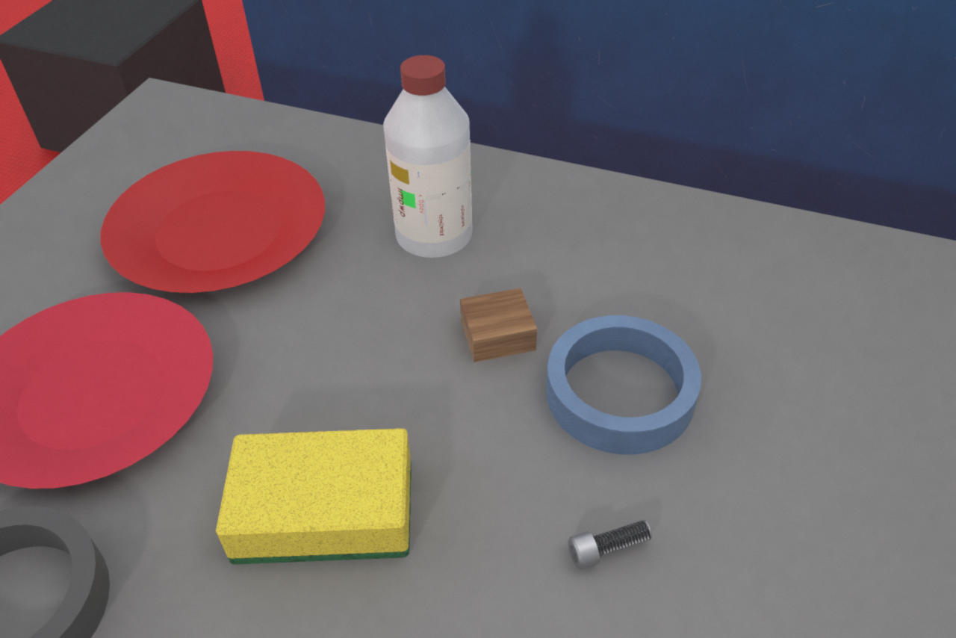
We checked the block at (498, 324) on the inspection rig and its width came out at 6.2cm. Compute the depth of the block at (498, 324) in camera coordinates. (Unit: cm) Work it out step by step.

Real span ≈ 6.2 cm (given)
Endpoints: (464, 331), (532, 318)
Span in the image = sqrt((532 - 464)^2 + (331 - 318)^2) = 69 px
Focal length ≈ 870 px
Distance = focal length * real span / span in the image = 870 * 6.2 / 69 = 78.2 cm
